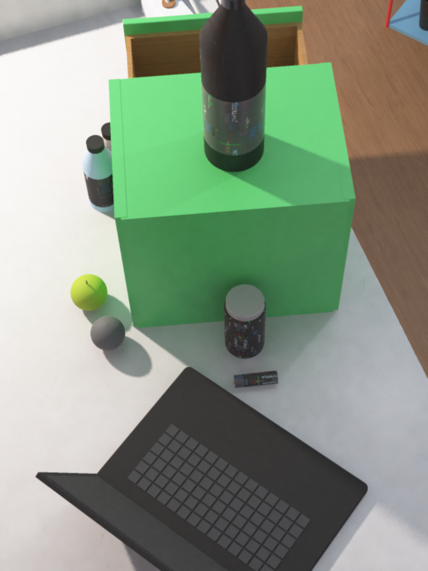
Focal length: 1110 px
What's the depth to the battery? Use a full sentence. The battery has a depth from the camera of 1.78 m.
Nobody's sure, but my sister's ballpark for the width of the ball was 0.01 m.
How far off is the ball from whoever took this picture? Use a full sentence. The ball has a depth from the camera of 1.79 m.
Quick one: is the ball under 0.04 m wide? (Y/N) N
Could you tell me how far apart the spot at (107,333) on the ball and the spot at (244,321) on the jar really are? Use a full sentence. In the real scene, the spot at (107,333) on the ball and the spot at (244,321) on the jar are separated by 0.23 m, point to point.
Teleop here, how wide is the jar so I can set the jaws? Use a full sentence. Measured across, the jar comes to 0.06 m.
